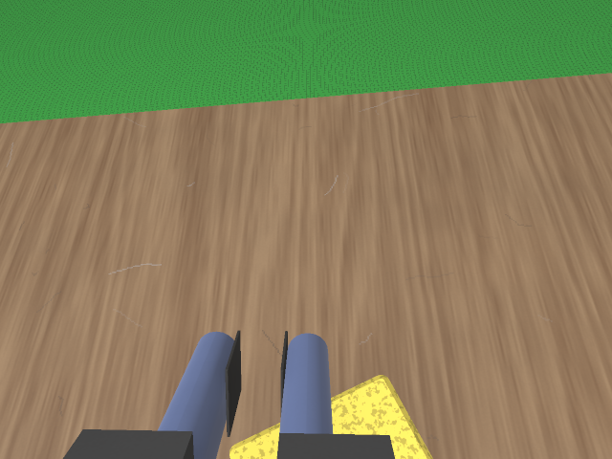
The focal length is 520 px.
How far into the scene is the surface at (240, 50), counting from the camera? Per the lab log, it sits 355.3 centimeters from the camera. The camera is separated from the surface at (240, 50) by 355.3 centimeters.
